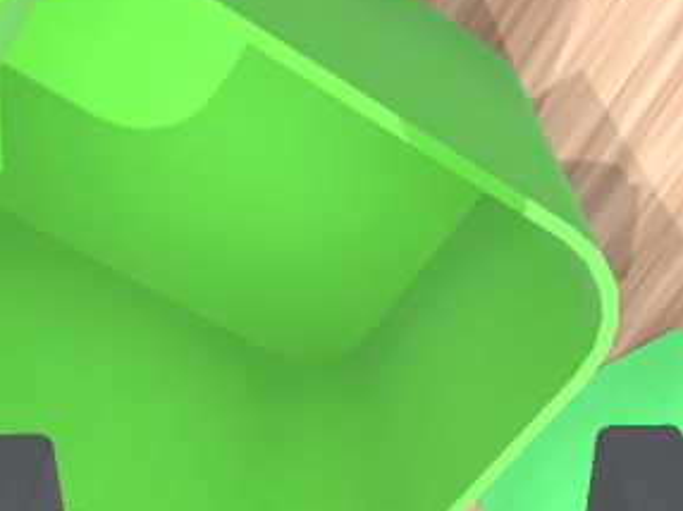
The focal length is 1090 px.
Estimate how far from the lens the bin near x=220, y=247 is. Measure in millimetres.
219 mm
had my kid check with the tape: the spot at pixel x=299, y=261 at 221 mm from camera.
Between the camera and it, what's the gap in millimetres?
221 mm
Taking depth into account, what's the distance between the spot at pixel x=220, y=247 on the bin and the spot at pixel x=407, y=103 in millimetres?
88 mm
